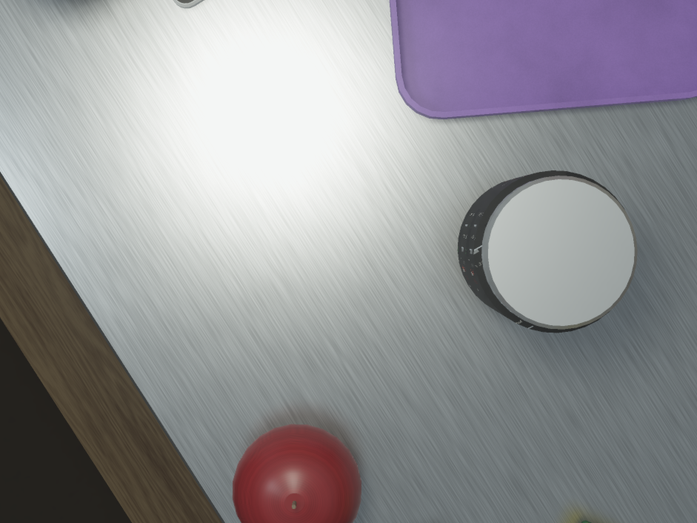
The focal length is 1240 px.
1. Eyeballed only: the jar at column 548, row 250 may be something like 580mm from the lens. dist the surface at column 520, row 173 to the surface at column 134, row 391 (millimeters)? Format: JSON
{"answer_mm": 997}
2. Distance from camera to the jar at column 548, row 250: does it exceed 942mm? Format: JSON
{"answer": false}
